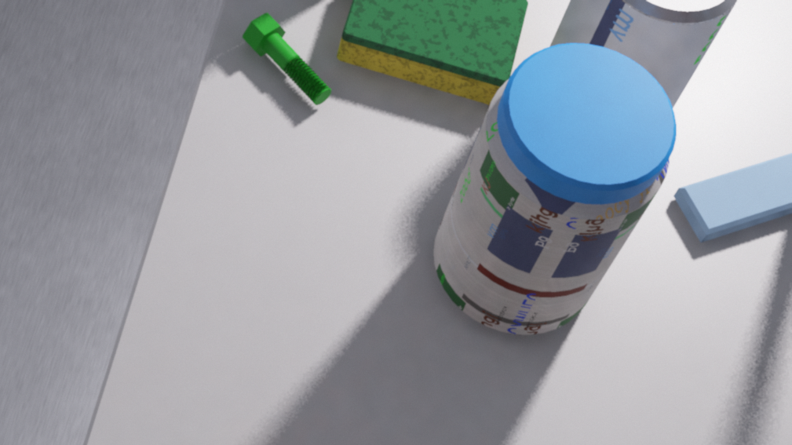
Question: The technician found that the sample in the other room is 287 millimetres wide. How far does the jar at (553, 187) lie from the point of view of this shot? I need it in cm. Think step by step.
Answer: True span: about 8.1 cm
Endpoints: (475, 140), (628, 237)
Apparent span = sqrt((628 - 475)^2 + (237 - 140)^2) = 181 px
Focal length: about 1530 px
Distance = focal length * true span / apparent span = 1530 * 8.1 / 181 = 68.5 cm
